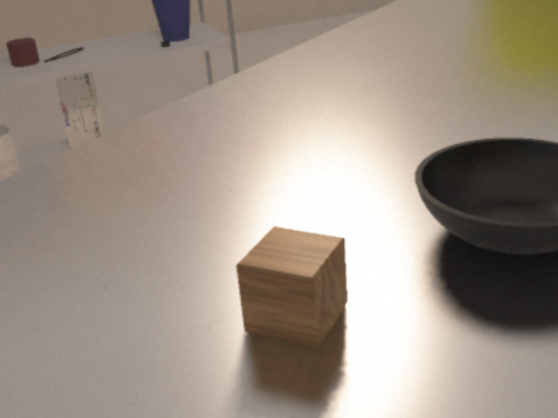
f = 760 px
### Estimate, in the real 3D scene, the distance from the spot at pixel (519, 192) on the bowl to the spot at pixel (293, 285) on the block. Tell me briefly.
approx 0.15 meters

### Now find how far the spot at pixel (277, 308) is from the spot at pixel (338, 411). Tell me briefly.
It's about 0.047 meters.

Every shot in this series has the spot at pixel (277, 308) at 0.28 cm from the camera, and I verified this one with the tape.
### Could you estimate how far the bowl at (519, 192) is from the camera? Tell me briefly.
That's 0.364 meters.

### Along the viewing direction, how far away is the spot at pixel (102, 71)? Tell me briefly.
That's 3.277 meters.

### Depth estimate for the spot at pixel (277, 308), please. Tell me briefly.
0.28 cm can't be right. It looks like about 0.28 meters.

